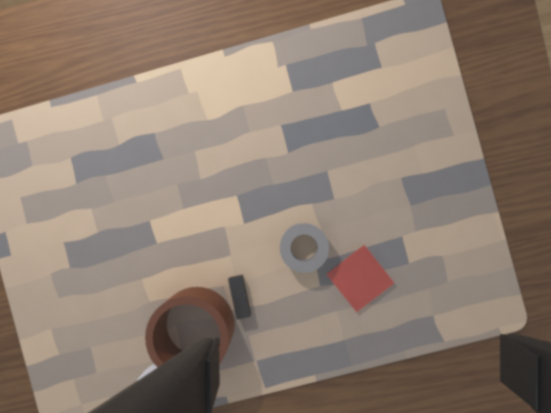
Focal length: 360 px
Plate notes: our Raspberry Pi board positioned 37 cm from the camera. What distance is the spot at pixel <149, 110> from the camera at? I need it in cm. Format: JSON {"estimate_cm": 44}
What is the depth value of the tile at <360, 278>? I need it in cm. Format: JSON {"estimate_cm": 43}
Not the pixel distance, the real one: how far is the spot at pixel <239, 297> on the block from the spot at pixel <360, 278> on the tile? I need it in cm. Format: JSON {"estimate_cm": 15}
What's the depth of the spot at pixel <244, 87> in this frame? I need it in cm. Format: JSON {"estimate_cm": 44}
